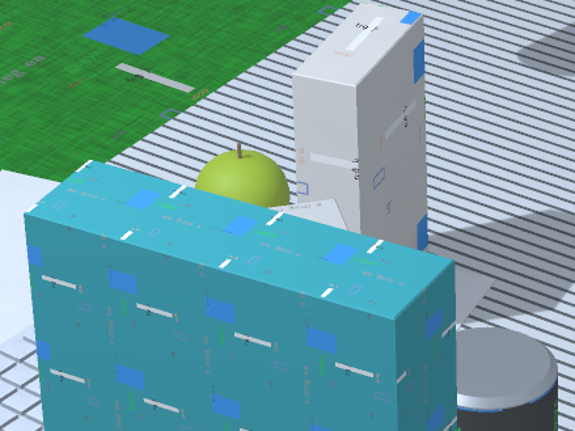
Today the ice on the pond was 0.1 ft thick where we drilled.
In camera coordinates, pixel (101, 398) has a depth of 5 ft.
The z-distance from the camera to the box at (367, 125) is 6.1 ft.
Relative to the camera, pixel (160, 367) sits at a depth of 4.9 ft.
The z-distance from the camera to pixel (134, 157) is 6.9 ft.
